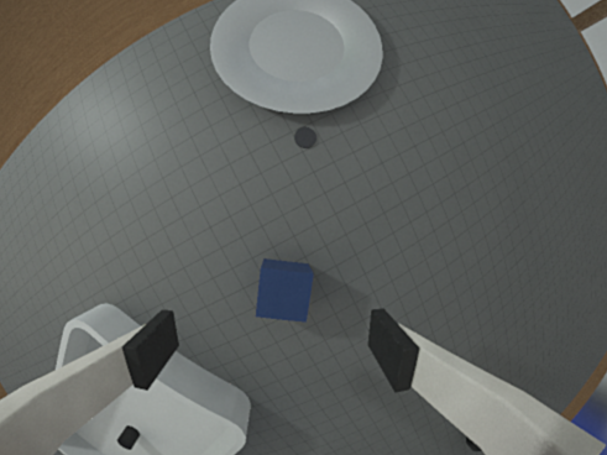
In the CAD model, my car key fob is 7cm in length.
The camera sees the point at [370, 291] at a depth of 23cm.
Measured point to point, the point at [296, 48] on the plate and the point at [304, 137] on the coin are 9cm apart.
